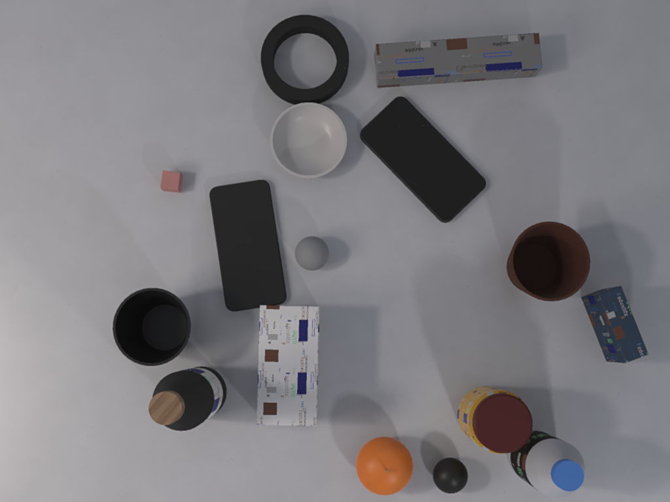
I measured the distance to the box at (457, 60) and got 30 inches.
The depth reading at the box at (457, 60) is 30 inches.
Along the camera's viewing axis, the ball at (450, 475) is 29 inches out.
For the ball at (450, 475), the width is 1 inch.
